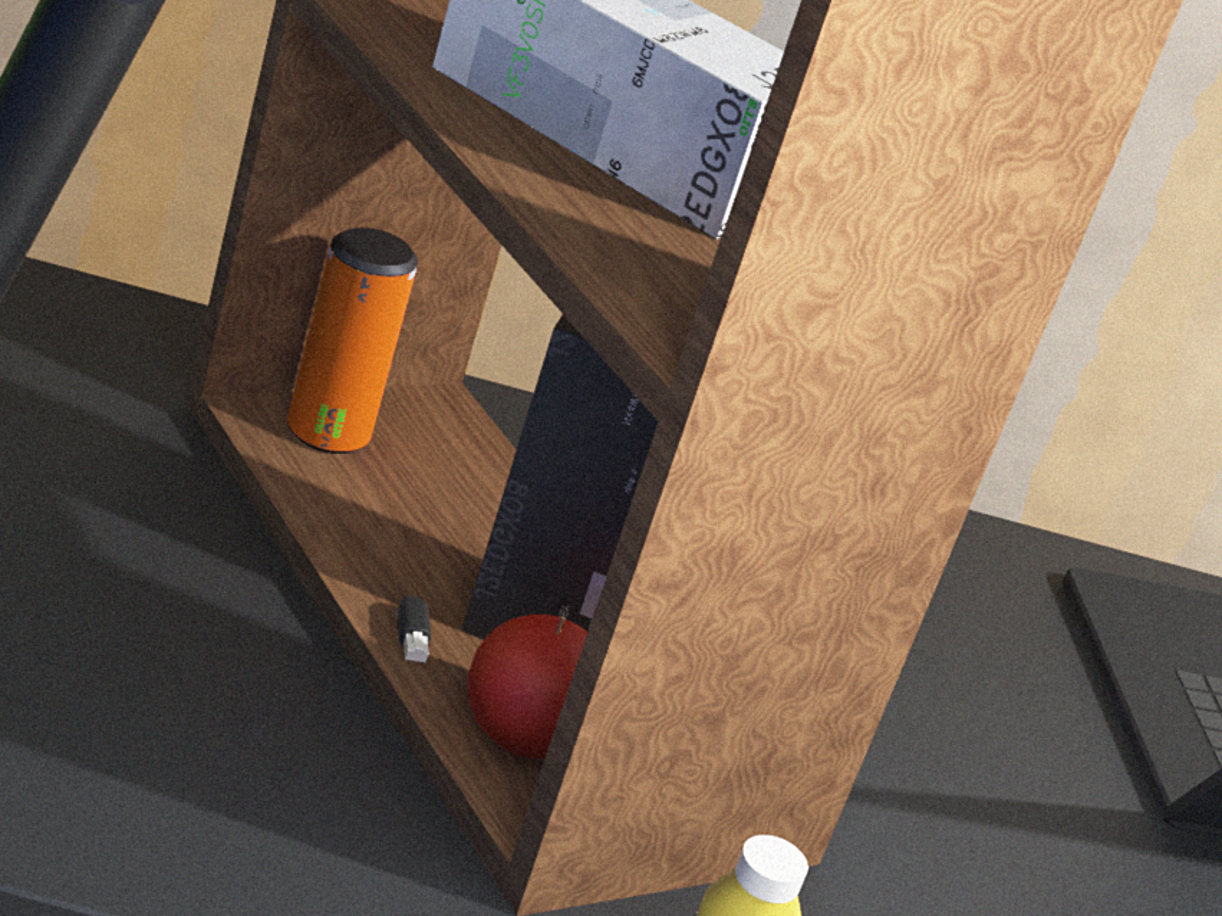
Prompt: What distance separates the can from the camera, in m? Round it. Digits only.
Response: 1.5

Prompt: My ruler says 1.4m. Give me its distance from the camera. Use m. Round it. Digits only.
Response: 1.4

